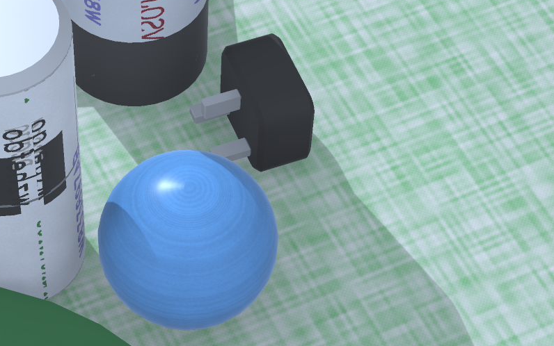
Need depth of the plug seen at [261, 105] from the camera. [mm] 715
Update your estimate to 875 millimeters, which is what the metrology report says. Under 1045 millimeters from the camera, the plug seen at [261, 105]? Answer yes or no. Yes.
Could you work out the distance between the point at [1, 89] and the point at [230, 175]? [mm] 128
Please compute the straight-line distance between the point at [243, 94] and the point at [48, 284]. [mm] 129
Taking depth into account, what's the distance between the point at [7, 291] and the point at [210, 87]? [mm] 168
